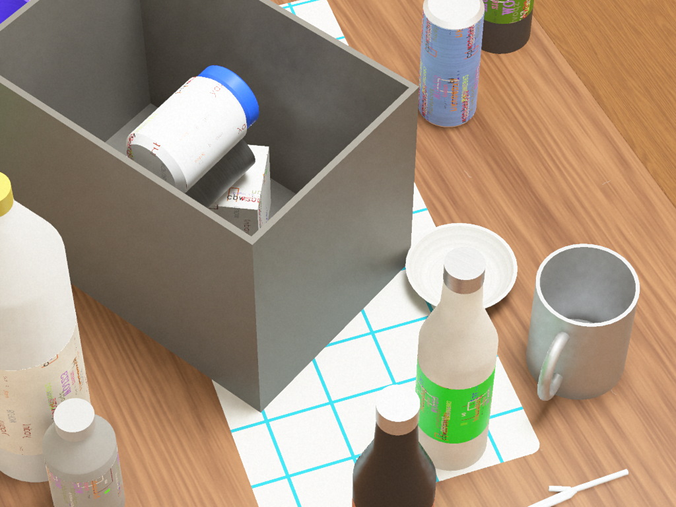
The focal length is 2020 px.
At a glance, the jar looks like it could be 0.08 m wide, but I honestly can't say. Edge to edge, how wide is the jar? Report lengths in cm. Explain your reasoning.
Depth ≈ 156.9 cm
Edges: (167, 99), (222, 157)
Span in the image = √((222 − 167)² + (157 − 99)²) = 80 px
Real span = depth × span in the image / focal length = 156.9 × 80 / 2020 = 6.2 cm
